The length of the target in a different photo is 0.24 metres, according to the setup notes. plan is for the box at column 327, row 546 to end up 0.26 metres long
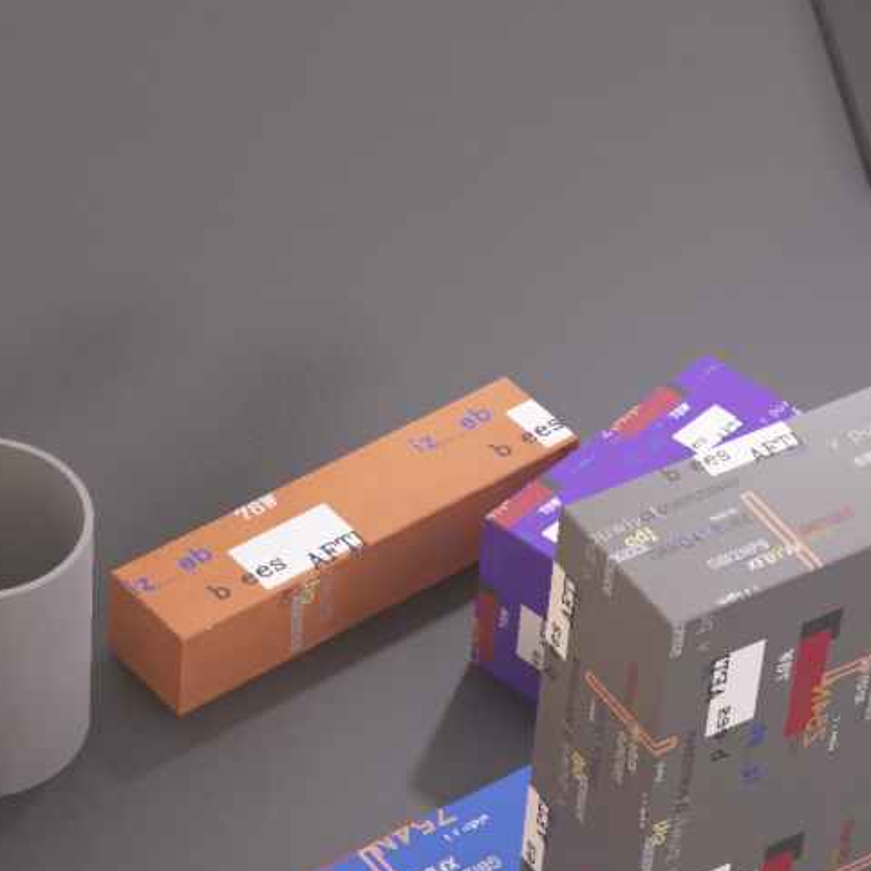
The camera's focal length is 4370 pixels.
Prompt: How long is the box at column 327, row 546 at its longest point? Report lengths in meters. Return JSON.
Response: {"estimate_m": 0.2}

